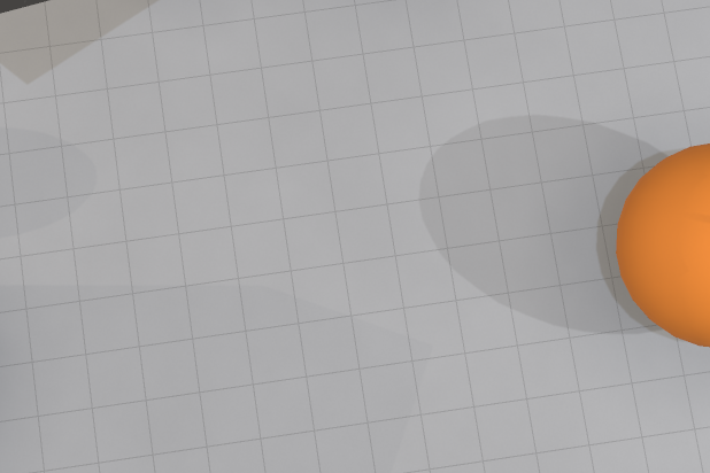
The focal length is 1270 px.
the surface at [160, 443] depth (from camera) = 488 mm.
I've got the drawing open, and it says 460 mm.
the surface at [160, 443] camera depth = 460 mm.
